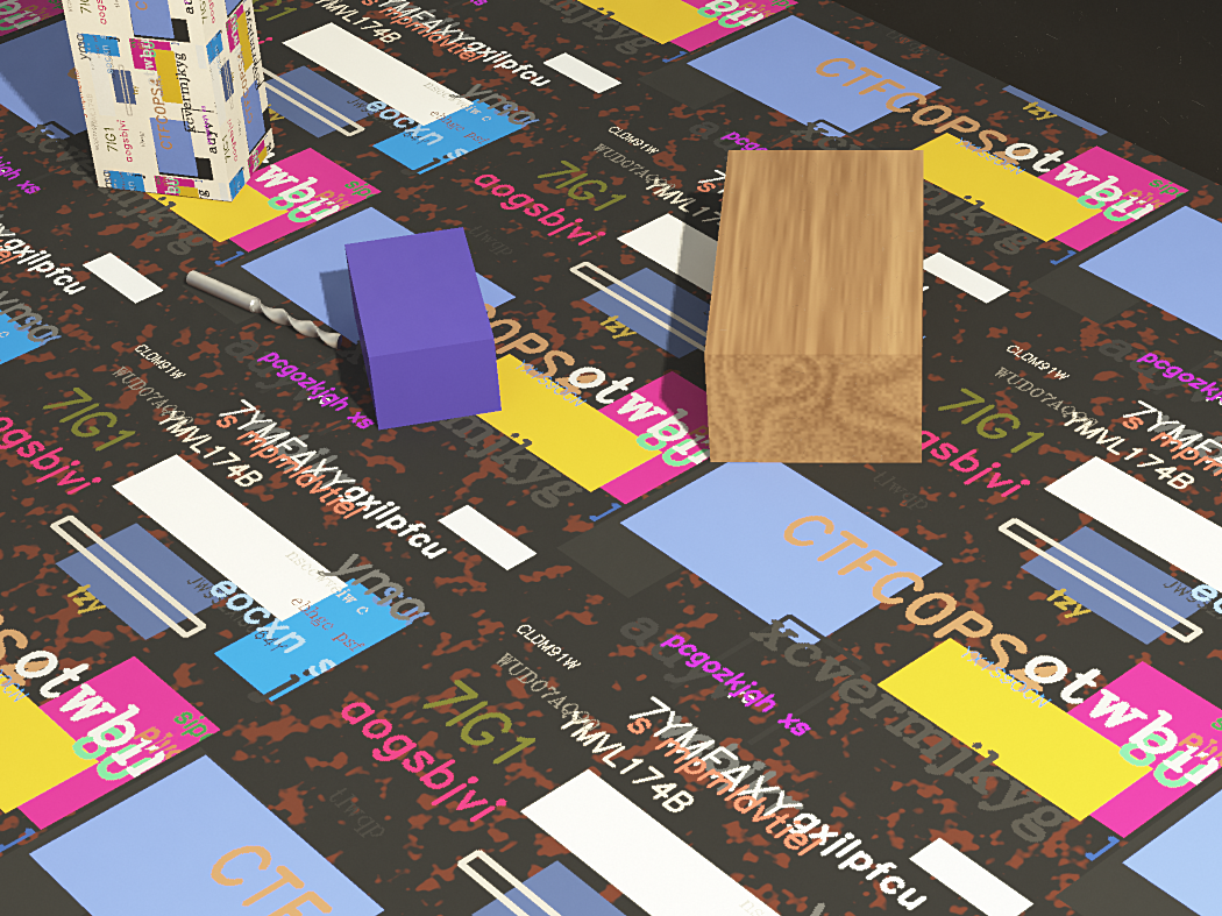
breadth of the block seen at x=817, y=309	60 millimeters
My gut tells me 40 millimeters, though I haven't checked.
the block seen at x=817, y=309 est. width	60 millimeters
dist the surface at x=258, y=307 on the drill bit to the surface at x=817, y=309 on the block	185 millimeters
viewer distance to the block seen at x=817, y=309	813 millimeters
